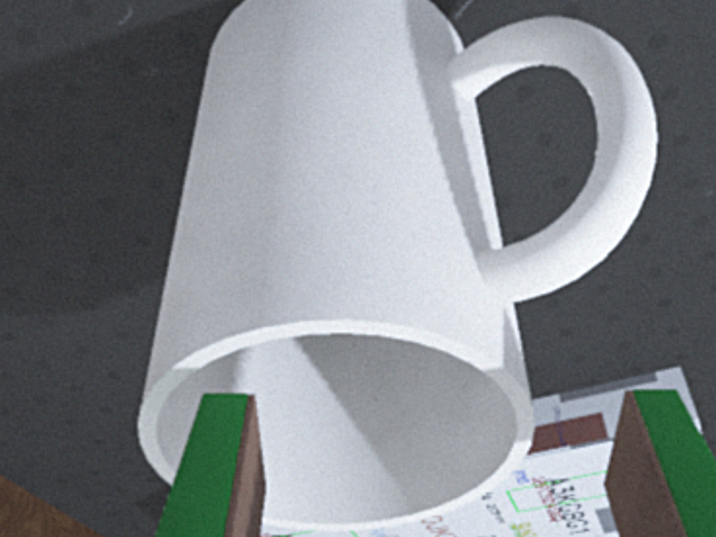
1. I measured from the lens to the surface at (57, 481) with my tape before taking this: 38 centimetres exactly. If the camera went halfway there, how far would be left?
19 centimetres
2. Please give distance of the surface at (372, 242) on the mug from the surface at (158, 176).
12.9 centimetres
